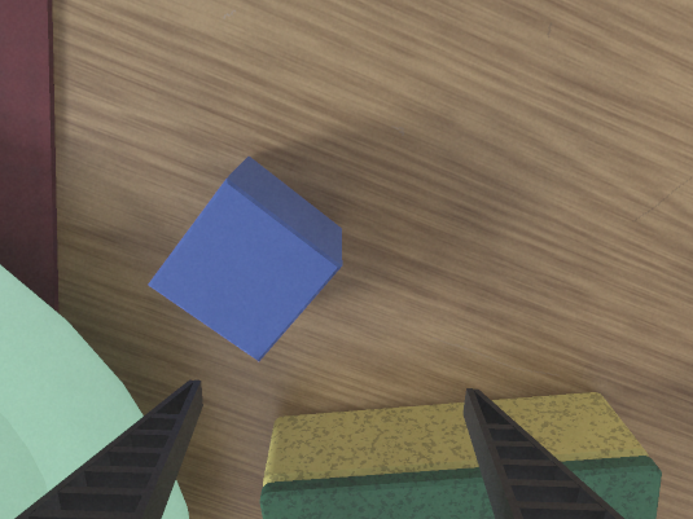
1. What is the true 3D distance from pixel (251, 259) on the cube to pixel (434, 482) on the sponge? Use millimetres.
About 79 mm apart.
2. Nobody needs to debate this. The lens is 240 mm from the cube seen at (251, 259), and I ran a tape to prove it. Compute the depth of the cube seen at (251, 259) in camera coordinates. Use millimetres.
It's 240 mm.
